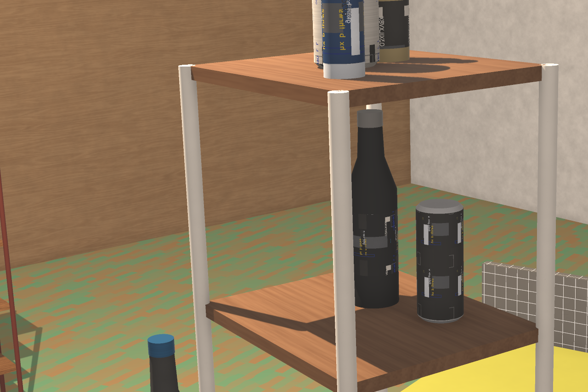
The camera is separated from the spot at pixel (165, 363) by 122 centimeters.
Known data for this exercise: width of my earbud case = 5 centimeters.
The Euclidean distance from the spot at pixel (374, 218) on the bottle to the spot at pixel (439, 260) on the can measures 10 centimeters.
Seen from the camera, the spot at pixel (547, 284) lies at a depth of 118 centimeters.
